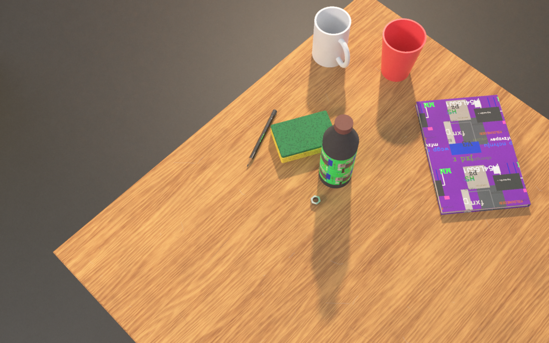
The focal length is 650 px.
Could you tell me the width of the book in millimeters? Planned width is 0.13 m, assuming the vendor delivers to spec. 163
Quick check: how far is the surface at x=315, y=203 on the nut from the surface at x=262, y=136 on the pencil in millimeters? 169
